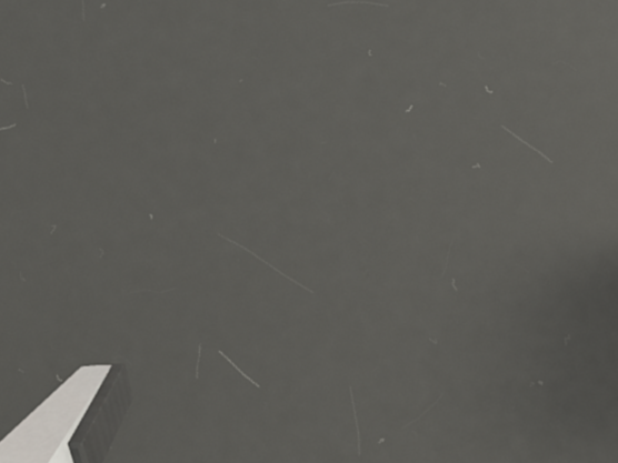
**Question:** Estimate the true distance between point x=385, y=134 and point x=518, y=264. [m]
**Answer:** 0.062

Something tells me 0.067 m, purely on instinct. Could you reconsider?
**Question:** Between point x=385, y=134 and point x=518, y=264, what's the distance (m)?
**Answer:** 0.062

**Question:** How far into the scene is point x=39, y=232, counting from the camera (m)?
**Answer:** 0.206

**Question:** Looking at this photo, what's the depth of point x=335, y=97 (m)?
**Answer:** 0.186

